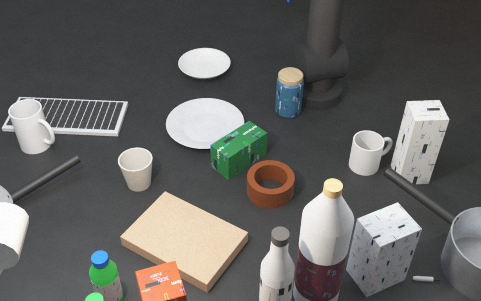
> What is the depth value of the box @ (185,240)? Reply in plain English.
Its depth is about 120 cm.
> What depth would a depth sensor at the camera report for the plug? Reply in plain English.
About 115.8 cm from the camera.
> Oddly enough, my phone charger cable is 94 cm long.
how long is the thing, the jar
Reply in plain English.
Looks like 13.1 cm.
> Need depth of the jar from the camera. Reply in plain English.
About 147.3 cm from the camera.
